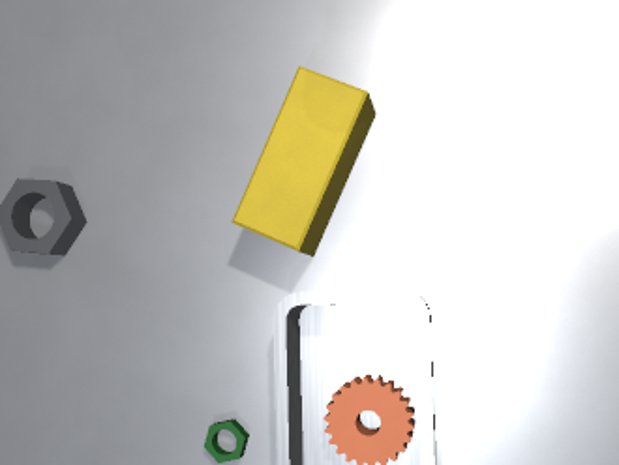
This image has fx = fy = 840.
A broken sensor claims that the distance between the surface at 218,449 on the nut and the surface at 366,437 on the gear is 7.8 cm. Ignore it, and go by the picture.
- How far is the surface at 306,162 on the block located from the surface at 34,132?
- I get 17.1 cm.
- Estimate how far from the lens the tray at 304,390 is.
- Estimated at 42.2 cm.
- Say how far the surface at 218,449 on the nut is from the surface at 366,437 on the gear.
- Close to 8.1 cm.
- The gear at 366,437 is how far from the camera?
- Its depth is about 39.4 cm.
